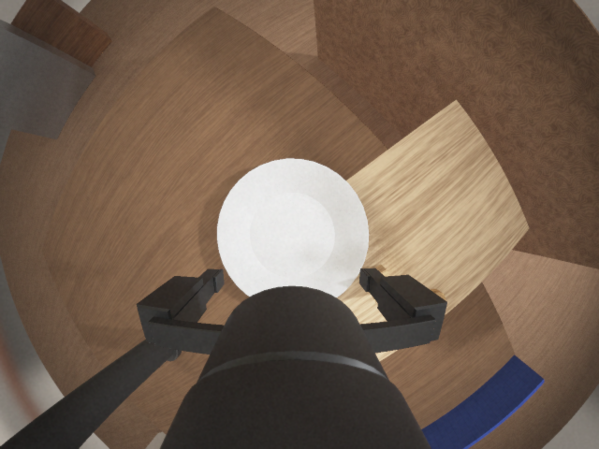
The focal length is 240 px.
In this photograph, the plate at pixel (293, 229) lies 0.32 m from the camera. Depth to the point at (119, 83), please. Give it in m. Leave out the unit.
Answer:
0.894
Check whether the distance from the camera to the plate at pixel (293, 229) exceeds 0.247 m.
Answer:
yes
